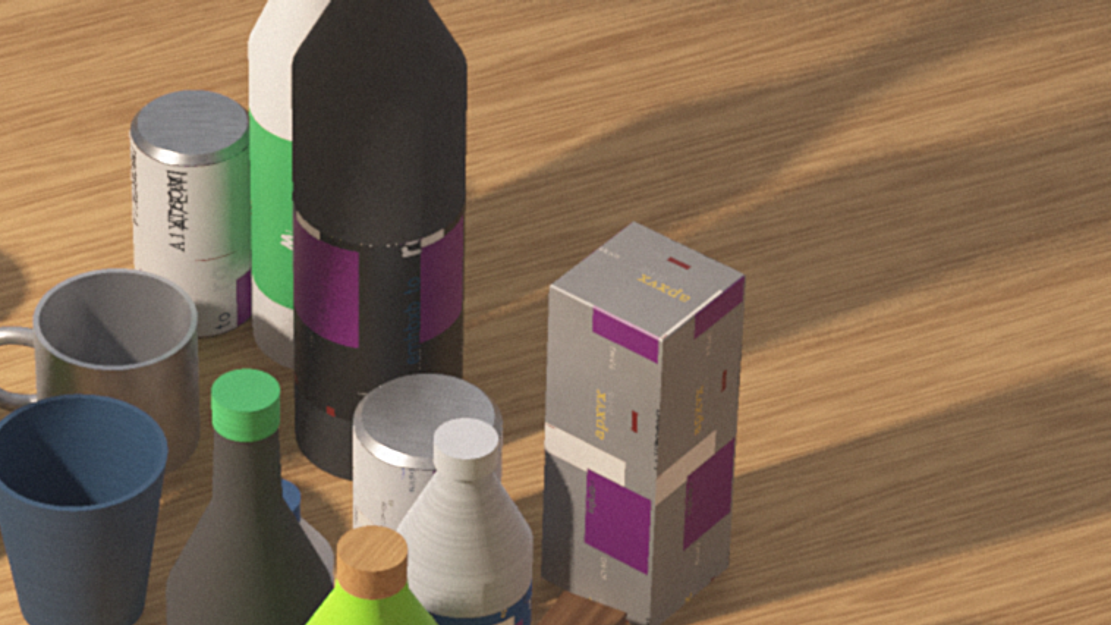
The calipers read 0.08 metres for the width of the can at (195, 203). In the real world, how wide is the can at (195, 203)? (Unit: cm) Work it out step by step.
Physical span ~ 8.0 cm (from the question)
There's nothing to calculate: the width is 8.0 cm.
